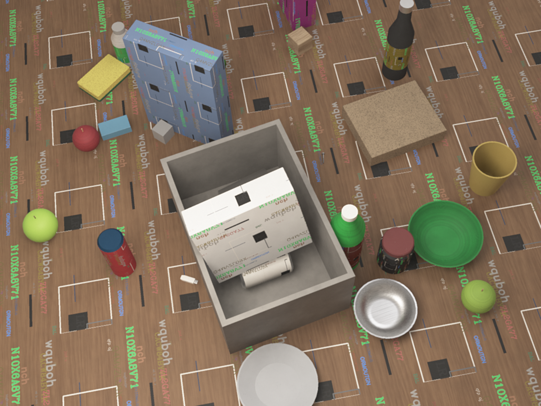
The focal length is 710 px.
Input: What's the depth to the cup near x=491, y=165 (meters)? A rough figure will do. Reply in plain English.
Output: The cup near x=491, y=165 sits about 1.6 meters away.
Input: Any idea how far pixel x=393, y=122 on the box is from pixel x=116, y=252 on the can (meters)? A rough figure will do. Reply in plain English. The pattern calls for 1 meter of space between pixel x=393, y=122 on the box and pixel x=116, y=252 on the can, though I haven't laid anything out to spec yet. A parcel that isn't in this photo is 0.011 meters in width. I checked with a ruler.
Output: ~0.7 meters
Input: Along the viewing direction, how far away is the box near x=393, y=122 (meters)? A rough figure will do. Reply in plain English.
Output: Roughly 1.6 meters.
